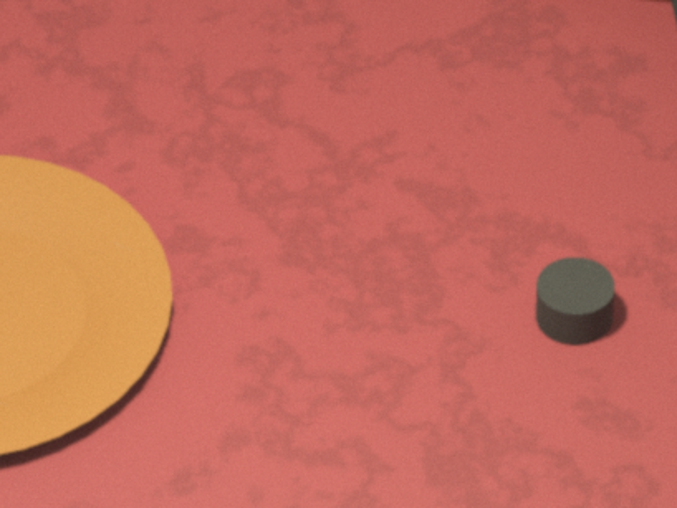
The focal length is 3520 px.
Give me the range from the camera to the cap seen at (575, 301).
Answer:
I'd estimate 2.09 meters.
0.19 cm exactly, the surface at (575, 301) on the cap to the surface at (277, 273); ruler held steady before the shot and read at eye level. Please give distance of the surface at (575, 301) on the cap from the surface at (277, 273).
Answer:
0.19 cm can't be right. It looks like about 0.19 meters.
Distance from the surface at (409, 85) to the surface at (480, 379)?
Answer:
They're about 0.26 meters apart.
